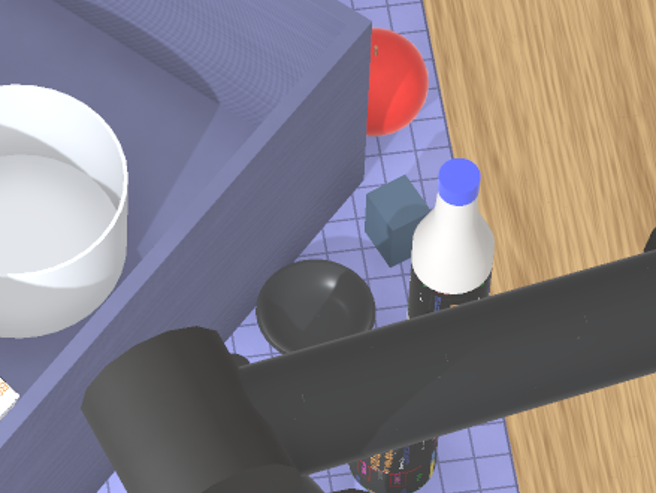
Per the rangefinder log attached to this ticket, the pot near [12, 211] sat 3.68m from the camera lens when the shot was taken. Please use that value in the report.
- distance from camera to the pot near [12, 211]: 3.68m.
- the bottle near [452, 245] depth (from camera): 3.47m.
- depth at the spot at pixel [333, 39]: 3.54m.
